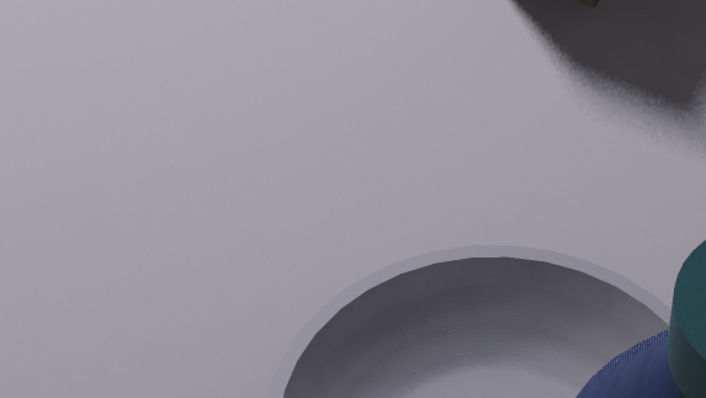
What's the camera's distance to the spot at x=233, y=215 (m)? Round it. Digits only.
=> 0.71
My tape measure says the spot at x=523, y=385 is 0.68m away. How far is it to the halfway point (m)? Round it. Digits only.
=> 0.34
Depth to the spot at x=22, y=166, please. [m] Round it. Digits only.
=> 0.72
